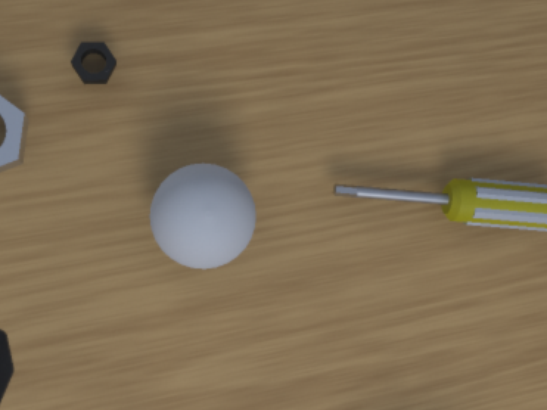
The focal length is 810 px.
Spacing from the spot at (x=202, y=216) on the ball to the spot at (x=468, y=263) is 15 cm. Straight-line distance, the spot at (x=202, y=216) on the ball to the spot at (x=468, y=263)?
15 cm
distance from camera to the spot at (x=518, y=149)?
42.4 cm
